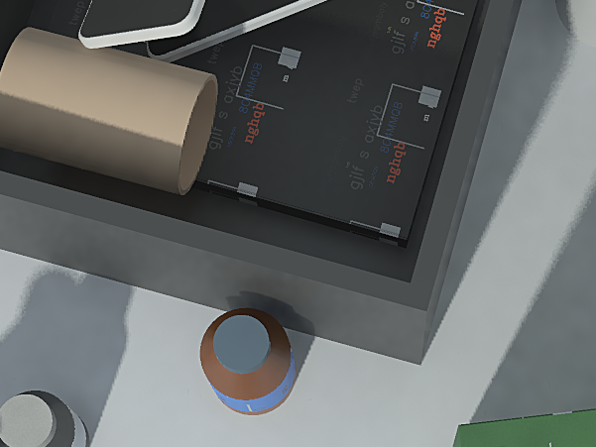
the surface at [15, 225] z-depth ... 110.4 centimetres
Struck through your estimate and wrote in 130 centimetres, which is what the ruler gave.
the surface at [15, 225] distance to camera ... 130 centimetres
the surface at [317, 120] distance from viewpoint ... 138.9 centimetres
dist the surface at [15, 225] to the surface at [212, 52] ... 20.2 centimetres
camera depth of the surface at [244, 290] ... 129.2 centimetres
